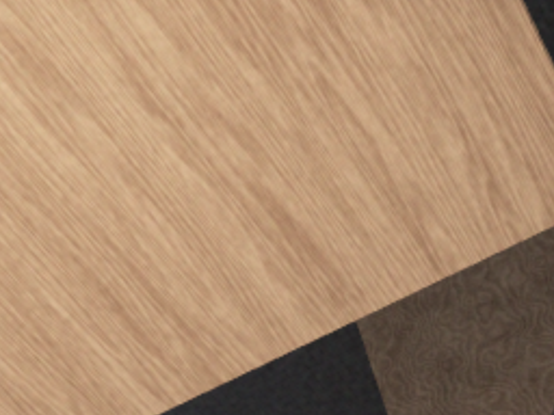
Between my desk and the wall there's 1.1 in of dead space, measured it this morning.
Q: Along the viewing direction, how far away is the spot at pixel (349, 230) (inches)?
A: 25.8 in.
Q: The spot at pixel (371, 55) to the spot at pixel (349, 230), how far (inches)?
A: 5 in.
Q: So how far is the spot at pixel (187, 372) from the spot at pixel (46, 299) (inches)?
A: 4.8 in.
